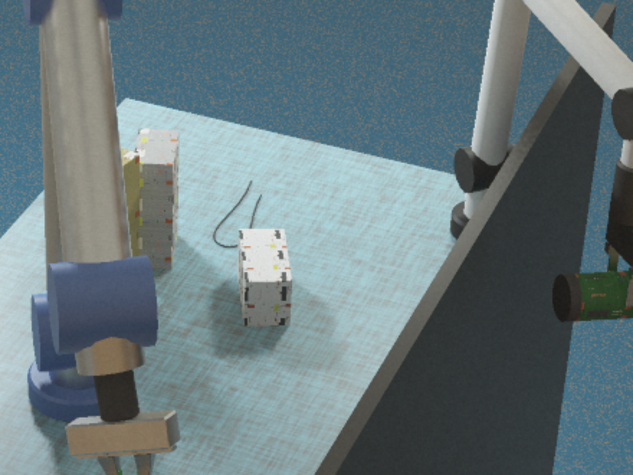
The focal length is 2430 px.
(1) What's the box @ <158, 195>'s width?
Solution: Just about 0.05 meters.
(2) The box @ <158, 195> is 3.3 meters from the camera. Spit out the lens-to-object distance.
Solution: It's 3.3 meters away.
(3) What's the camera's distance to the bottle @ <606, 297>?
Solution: Depth: 3.06 meters.
